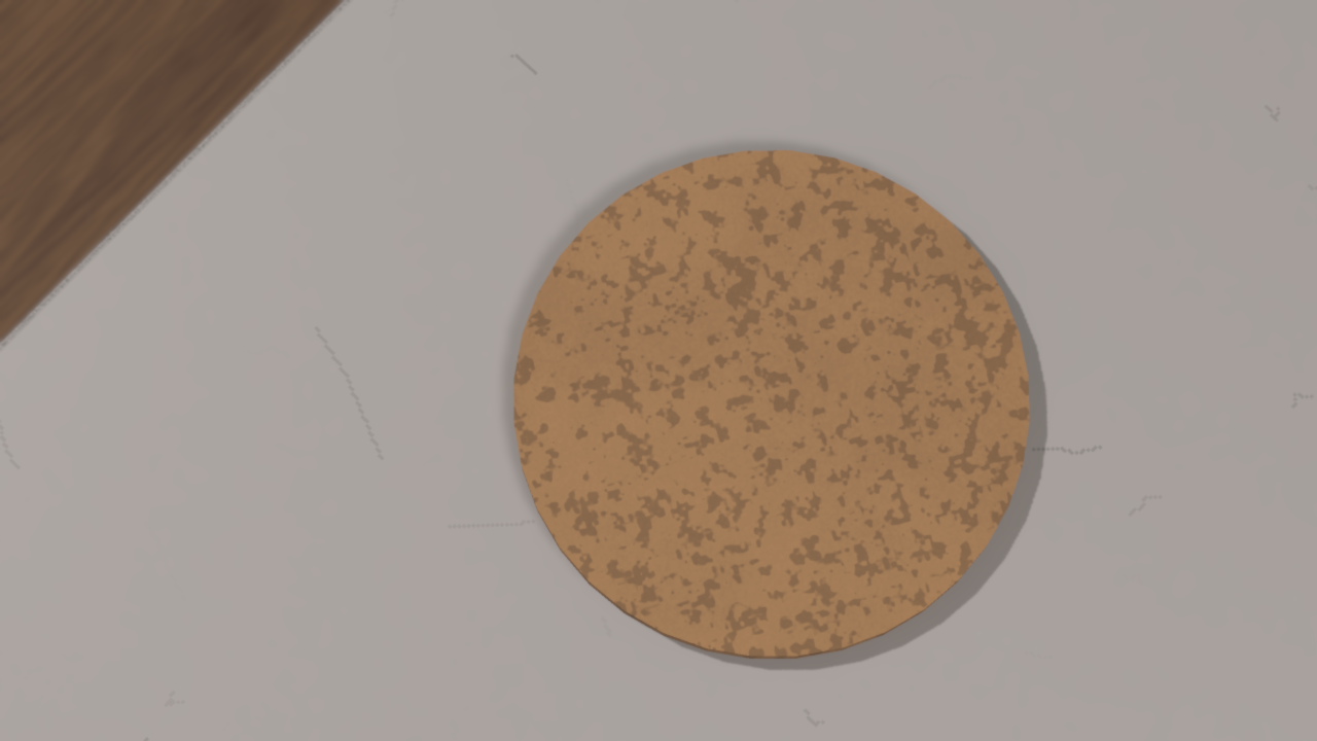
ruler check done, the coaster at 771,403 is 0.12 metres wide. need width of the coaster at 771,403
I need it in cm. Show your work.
Actual size: about 12.0 cm (given)
Answer: 12.0 cm
